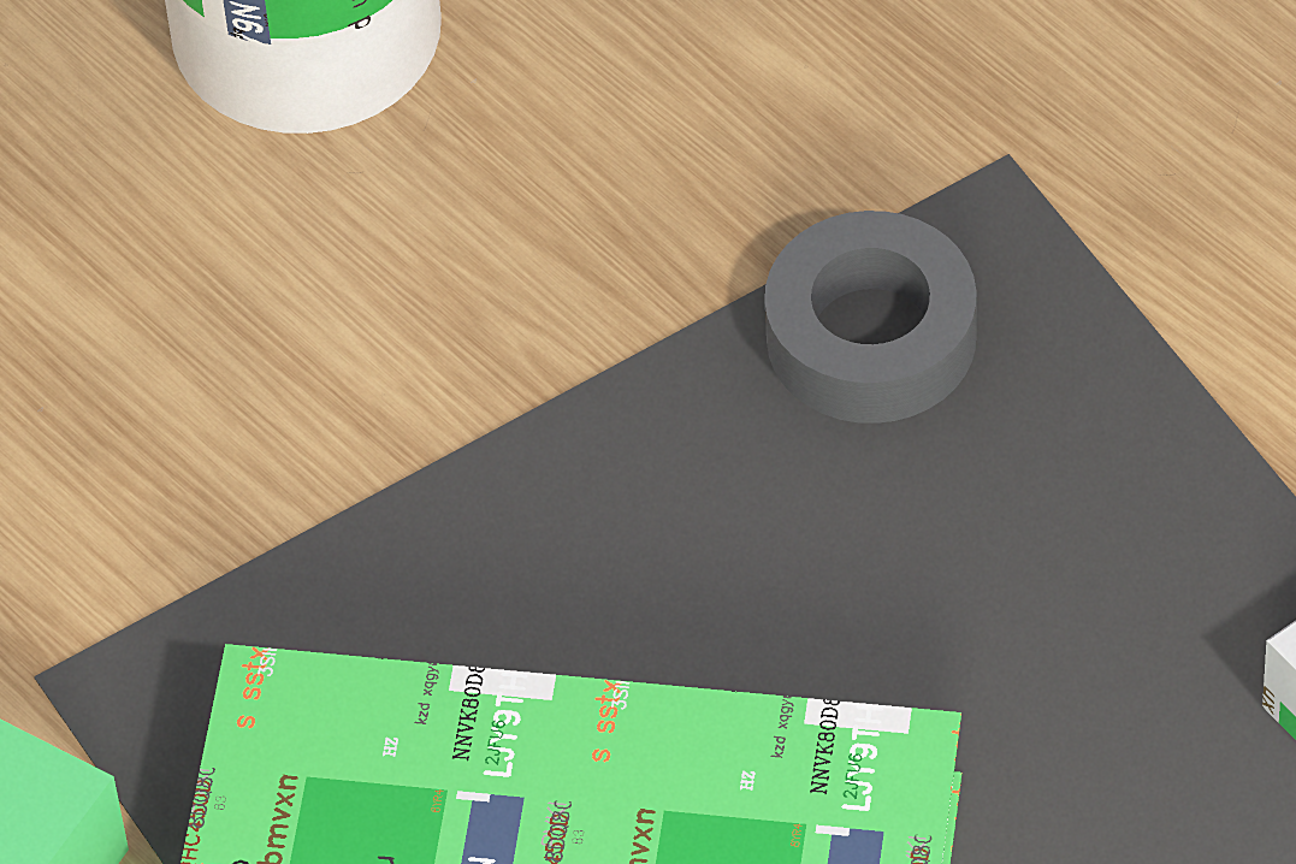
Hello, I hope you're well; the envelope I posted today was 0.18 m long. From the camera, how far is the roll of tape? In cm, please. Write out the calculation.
Physical size: about 5.6 cm
Opposite edges: (765, 321), (975, 312)
Size in pixels = sqrt((975 - 765)^2 + (321 - 312)^2) = 210 px
Focal length: about 6760 px
Depth = focal length * physical size / size in pixels = 6760 * 5.6 / 210 = 180.3 cm
